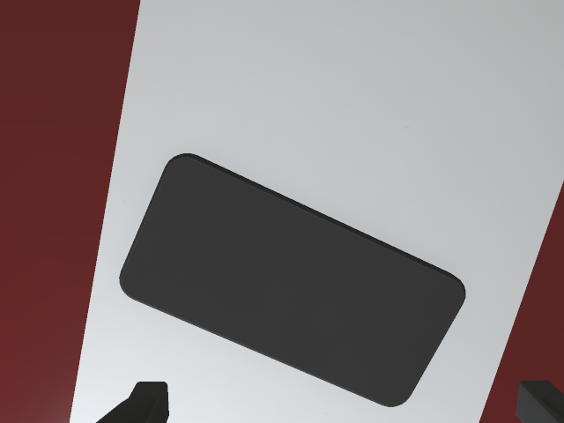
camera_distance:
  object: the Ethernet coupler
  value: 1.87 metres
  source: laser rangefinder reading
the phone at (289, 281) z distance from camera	0.21 metres
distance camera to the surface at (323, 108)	0.2 metres
